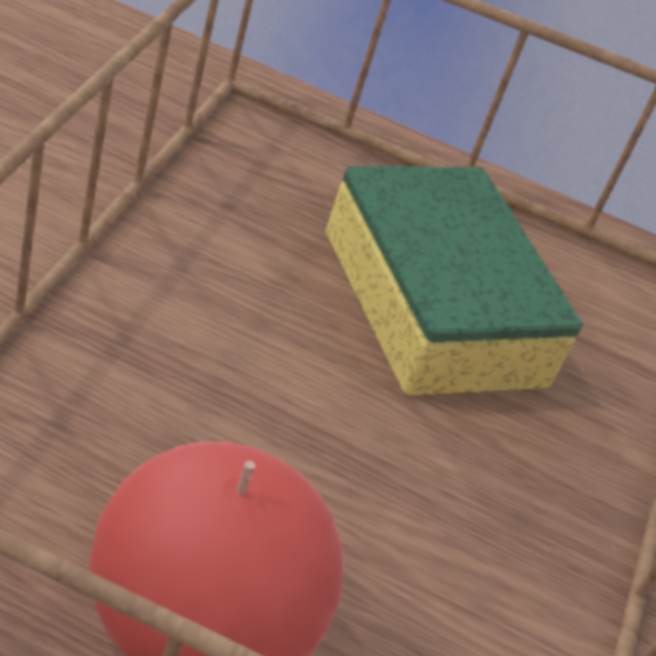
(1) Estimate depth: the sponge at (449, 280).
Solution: 44.8 centimetres
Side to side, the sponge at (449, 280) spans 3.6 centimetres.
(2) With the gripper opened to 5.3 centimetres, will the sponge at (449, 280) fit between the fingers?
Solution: Yes
